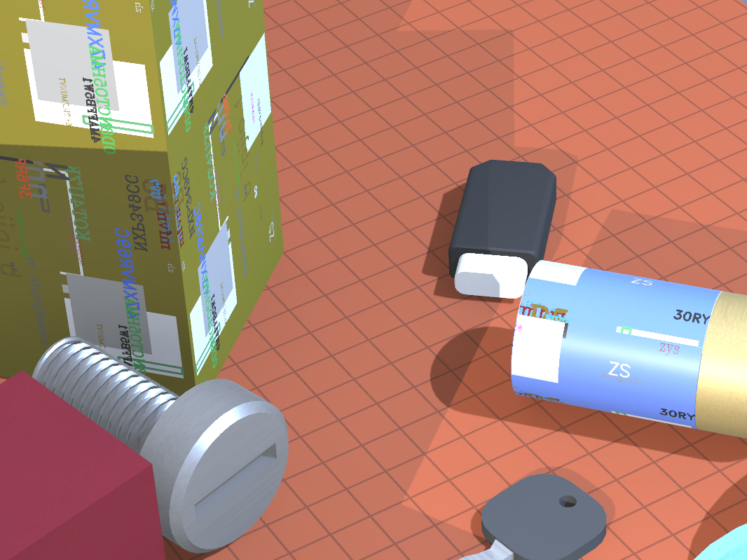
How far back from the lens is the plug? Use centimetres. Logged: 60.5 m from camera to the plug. 60.5 m can't be right. It looks like about 60.5 cm.
